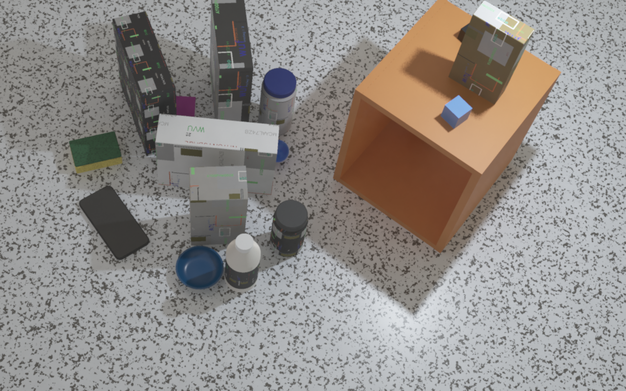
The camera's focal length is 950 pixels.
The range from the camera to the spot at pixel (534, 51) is 202 cm.
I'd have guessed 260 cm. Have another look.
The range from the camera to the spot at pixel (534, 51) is 202 cm.
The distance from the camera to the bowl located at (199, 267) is 170 cm.
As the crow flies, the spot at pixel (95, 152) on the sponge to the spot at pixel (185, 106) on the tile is 21 cm.
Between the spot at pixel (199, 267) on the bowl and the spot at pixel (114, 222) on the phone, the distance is 18 cm.
